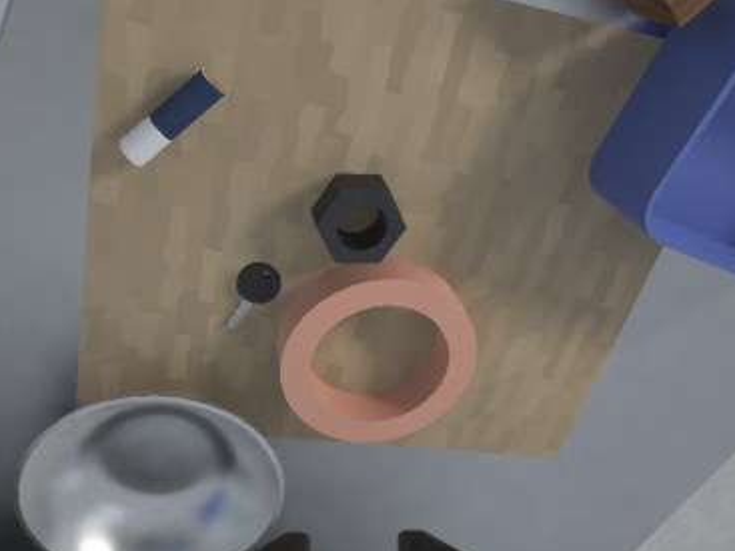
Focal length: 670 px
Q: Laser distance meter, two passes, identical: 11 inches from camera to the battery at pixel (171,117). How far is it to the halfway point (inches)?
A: 5.5 inches
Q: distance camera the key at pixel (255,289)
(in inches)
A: around 13.3 inches
